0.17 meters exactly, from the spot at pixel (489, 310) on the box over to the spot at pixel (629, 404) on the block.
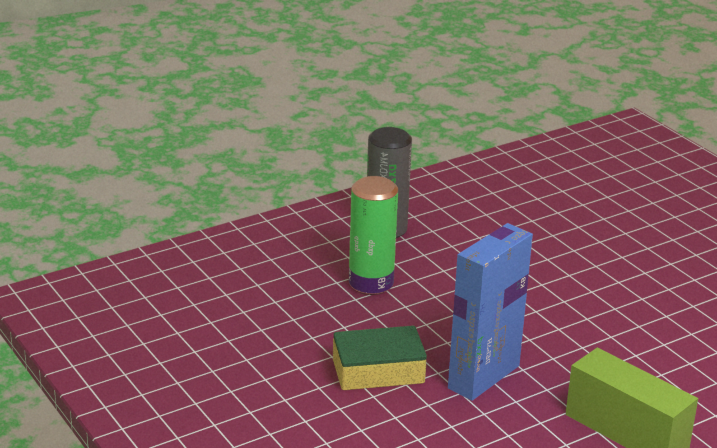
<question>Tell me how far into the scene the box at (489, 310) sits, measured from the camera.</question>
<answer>1.57 meters</answer>
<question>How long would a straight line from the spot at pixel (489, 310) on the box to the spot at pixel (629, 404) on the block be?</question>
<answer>0.17 meters</answer>
